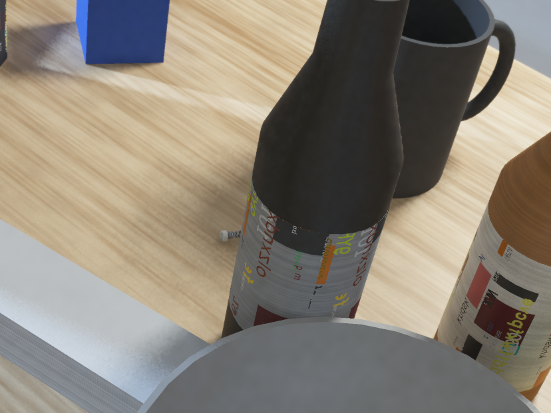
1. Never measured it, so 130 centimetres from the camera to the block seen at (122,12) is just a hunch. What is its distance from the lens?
approx. 63.9 centimetres
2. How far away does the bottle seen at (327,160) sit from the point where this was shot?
approx. 38.3 centimetres
